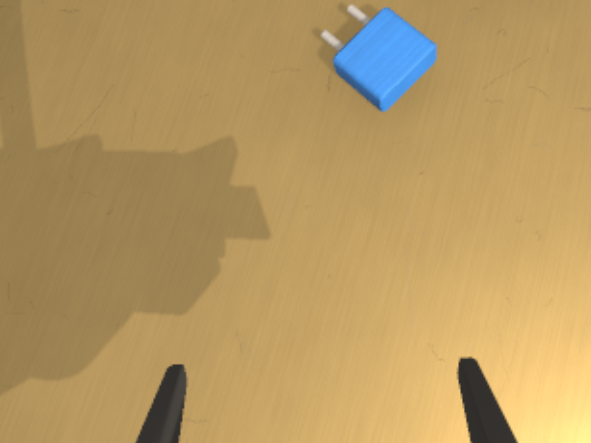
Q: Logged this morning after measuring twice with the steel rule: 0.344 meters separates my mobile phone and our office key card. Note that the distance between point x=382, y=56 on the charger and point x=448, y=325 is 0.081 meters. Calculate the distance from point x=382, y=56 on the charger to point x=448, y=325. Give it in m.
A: 0.081 meters
